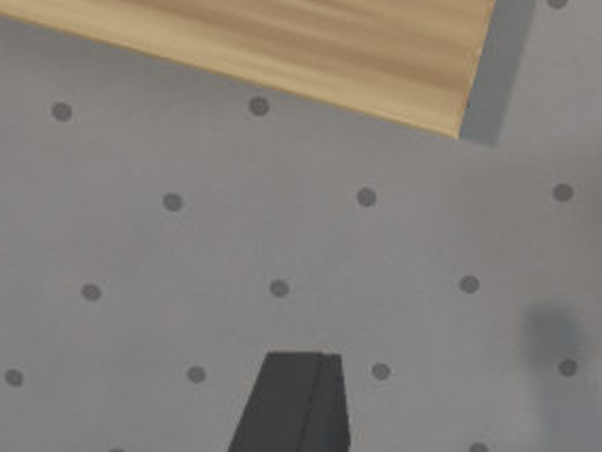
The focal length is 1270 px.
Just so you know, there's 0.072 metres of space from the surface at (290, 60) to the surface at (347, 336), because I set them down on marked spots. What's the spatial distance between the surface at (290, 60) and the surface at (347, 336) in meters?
0.072 metres.
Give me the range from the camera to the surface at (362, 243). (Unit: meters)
0.249 metres.
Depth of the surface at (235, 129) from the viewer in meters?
0.245 metres.
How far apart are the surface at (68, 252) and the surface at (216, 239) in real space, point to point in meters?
0.03 metres.
